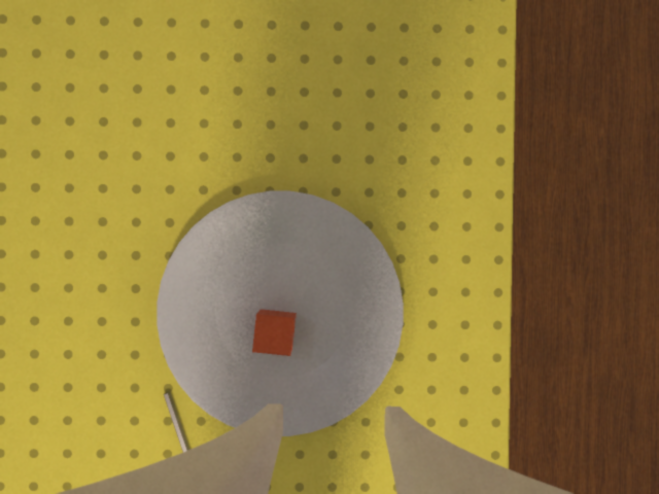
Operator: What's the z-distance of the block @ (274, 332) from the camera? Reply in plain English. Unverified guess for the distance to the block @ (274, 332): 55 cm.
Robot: Estimated at 40.6 cm.
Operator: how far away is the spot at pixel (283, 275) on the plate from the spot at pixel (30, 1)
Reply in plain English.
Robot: I'd say 33.5 cm.
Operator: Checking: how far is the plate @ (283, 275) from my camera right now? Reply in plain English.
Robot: The camera is 43.8 cm from the plate @ (283, 275).
